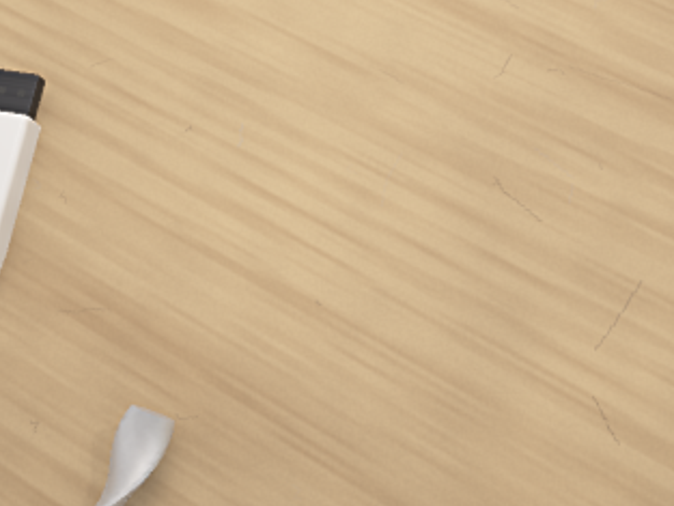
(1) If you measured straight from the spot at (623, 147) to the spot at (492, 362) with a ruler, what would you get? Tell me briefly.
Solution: About 2.4 inches apart.
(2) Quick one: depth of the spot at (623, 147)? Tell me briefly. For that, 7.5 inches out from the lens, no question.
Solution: That's 7.5 inches.
